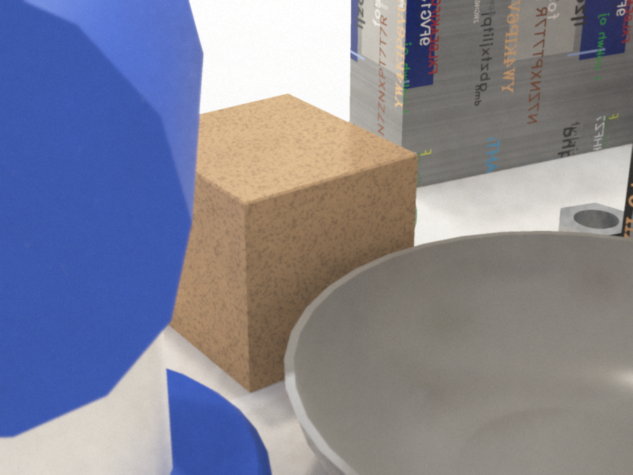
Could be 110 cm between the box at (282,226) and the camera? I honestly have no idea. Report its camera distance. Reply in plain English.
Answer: Around 41.5 cm.
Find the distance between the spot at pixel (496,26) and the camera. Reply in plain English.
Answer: It's about 58.6 cm away.
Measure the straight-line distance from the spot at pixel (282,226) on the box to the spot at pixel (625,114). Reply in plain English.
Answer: About 30.3 cm, straight-line.
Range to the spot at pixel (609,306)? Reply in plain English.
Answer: Depth: 44.4 cm.
